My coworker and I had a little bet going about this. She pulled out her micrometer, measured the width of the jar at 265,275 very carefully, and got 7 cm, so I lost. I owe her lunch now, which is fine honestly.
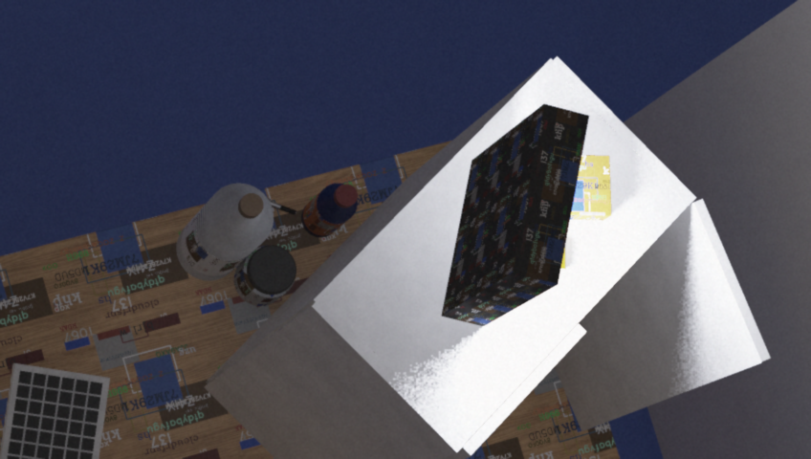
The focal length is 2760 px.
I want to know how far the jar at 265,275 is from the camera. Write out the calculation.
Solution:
Actual size = 7.0 cm (your figure)
Edges: (247, 256), (282, 294)
Apparent size = √((282 - 247)² + (294 - 256)²) = 52 px
Depth = focal length · actual size / apparent size = 2760 · 7.0 / 52 = 371.5 cm
